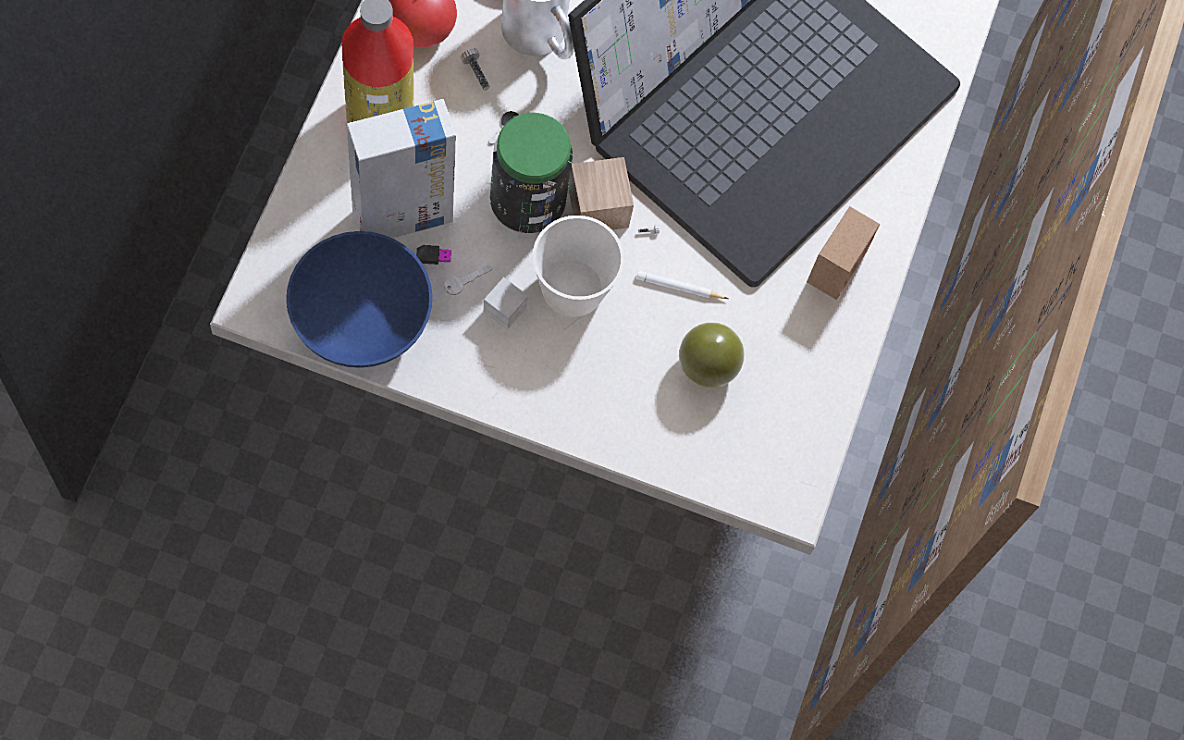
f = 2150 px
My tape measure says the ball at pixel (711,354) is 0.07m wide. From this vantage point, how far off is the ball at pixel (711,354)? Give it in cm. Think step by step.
Physical size ≈ 7.0 cm (from the question)
Opposite edges: (679, 354), (744, 354)
Size in the image = 744 − 679 = 65 px
Depth = focal length × physical size ÷ size in the image = 2150 × 7.0 ÷ 65 = 231.5 cm
